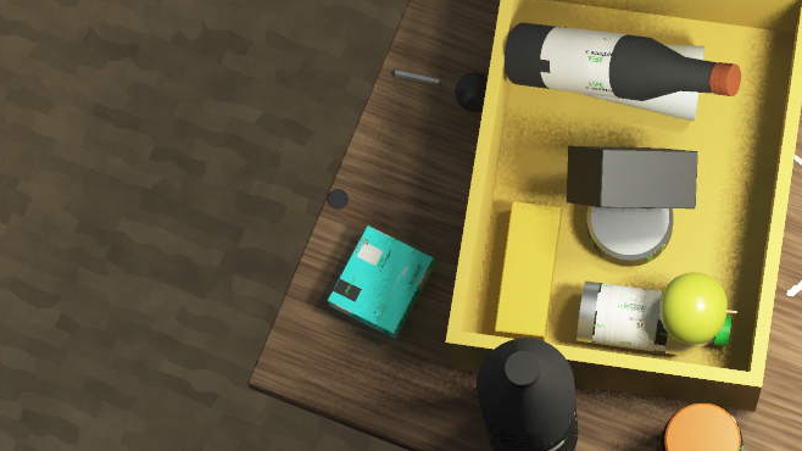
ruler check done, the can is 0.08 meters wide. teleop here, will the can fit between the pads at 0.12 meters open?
yes
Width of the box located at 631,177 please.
0.06 meters
